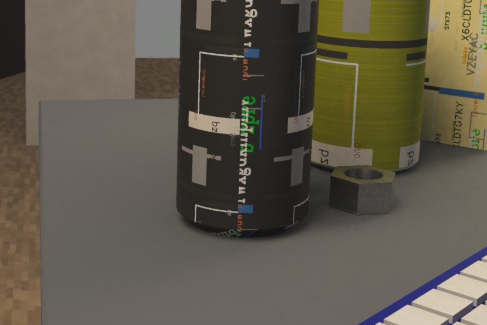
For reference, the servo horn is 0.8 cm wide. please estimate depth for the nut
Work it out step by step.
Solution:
Real span ≈ 3.3 cm
Edge pixels: (329, 188), (393, 191)
Span in pixels = √((393 - 329)² + (191 - 188)²) = 64 px
Focal length ≈ 900 px
Distance = focal length × real span / span in pixels = 900 × 3.3 / 64 = 46.4 cm
